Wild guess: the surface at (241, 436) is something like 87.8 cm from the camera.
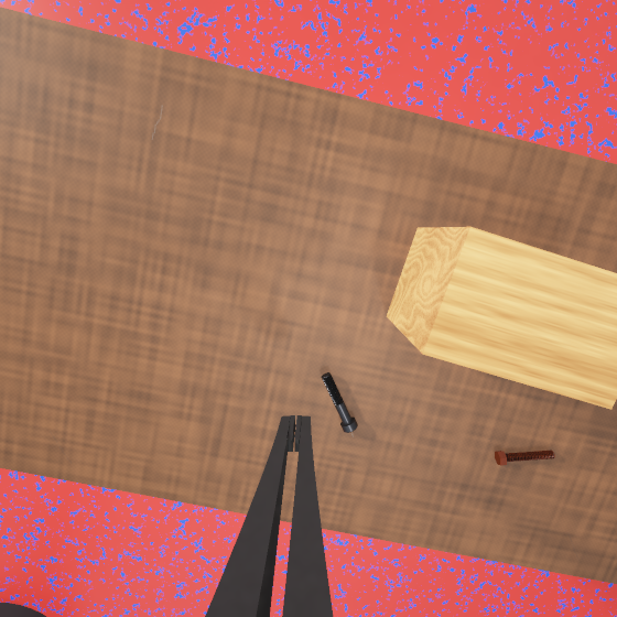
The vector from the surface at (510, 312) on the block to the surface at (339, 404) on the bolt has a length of 10.8 cm.
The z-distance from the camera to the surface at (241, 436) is 23.1 cm.
